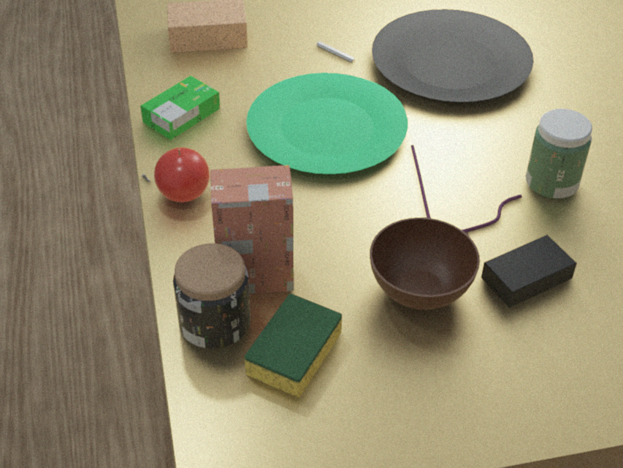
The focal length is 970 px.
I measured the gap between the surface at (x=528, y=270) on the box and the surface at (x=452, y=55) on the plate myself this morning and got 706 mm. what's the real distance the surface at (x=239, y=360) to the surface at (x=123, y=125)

2298 mm.

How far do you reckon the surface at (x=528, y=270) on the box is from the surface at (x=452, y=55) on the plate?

706 mm.

